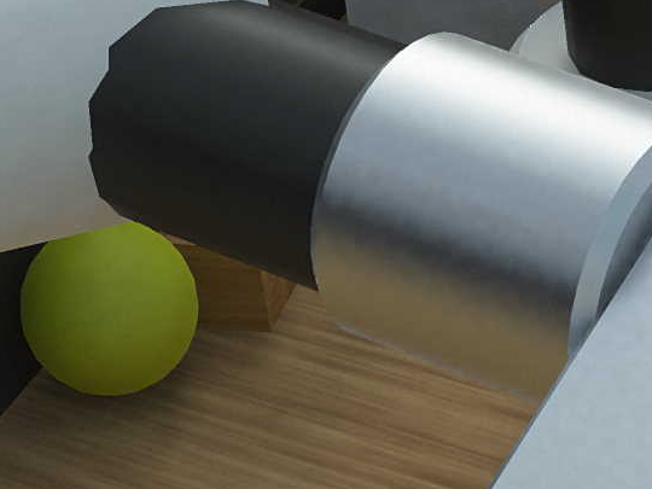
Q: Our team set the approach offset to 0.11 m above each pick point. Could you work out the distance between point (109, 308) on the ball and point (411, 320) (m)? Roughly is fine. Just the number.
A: 0.28
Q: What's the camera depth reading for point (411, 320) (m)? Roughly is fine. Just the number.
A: 0.75
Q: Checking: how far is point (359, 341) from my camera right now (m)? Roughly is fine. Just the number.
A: 1.06
